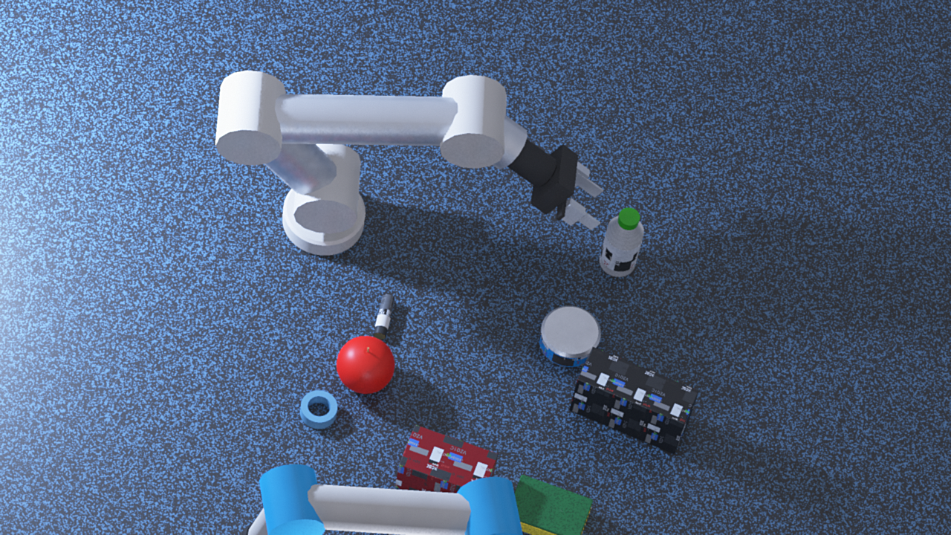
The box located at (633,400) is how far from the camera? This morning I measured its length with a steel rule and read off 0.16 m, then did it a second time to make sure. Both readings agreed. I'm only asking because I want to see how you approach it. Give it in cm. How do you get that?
Actual span = 16.0 cm (as stated)
Endpoints: (579, 377), (687, 422)
Apparent span = sqrt((687 - 579)^2 + (422 - 377)^2) = 117 px
Focal length: about 3400 px
Depth = focal length * actual span / apparent span = 3400 * 16.0 / 117 = 465.0 cm
